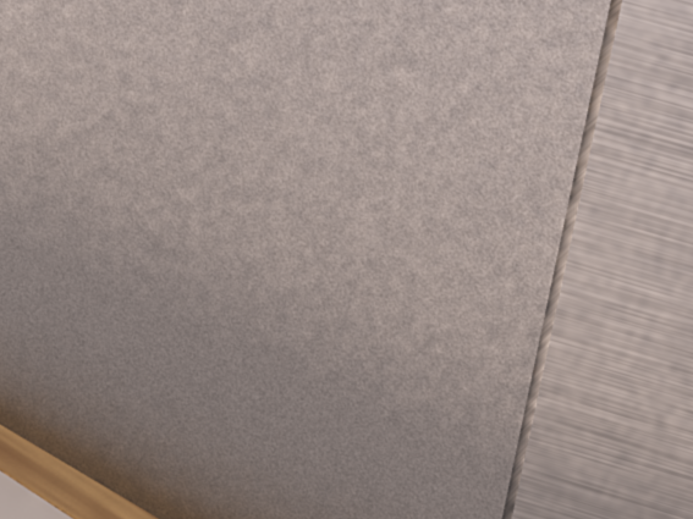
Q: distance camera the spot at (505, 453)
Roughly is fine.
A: Around 66 centimetres.
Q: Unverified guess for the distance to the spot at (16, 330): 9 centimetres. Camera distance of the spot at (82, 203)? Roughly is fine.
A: Around 71 centimetres.
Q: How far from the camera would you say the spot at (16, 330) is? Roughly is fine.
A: Around 75 centimetres.
